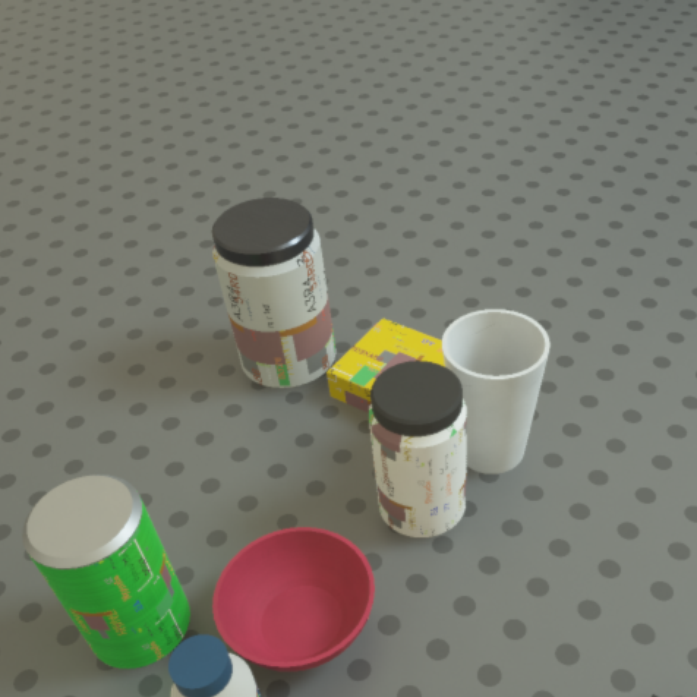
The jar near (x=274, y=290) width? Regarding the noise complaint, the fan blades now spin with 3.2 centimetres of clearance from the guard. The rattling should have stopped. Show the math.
Distance from the camera: about 64.1 cm
Opposite edges: (225, 305), (324, 280)
Span in the image = sqrt((324 - 225)^2 + (305 - 280)^2) = 102 px
Focal length: about 810 px
Real span = distance from the camera * span in the image / focal length = 64.1 * 102 / 810 = 8.1 cm
